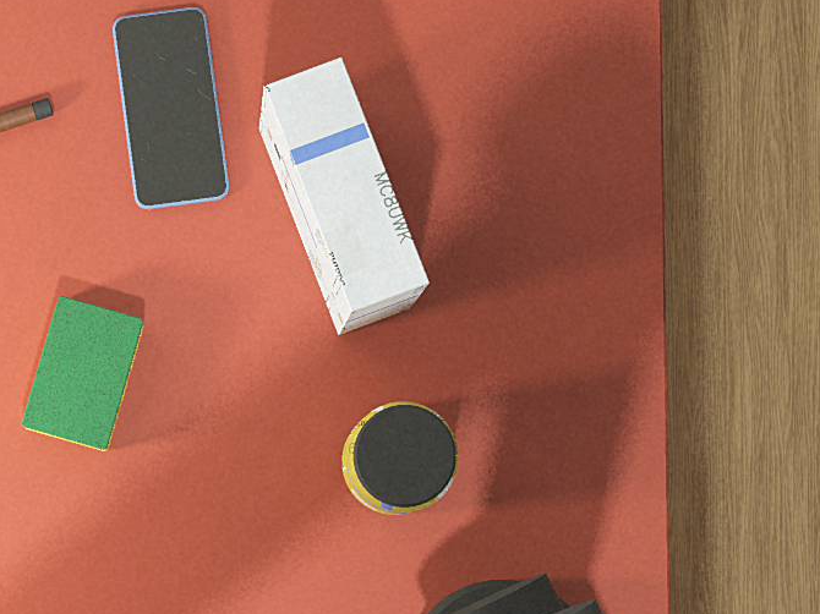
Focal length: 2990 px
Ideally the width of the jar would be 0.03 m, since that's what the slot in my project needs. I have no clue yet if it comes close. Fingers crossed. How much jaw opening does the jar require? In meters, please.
0.08

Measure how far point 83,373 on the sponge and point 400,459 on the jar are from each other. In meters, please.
0.25

